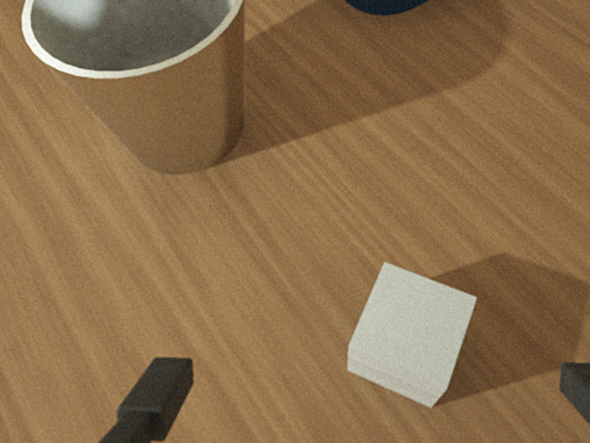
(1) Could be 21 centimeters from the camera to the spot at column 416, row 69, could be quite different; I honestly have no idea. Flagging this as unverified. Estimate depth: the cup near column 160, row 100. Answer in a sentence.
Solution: The depth is 19.7 centimeters.
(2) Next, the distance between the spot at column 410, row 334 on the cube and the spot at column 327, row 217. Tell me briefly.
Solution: Looks like 7.8 centimeters.
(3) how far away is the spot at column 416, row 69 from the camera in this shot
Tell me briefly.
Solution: Approximately 27.7 centimeters.
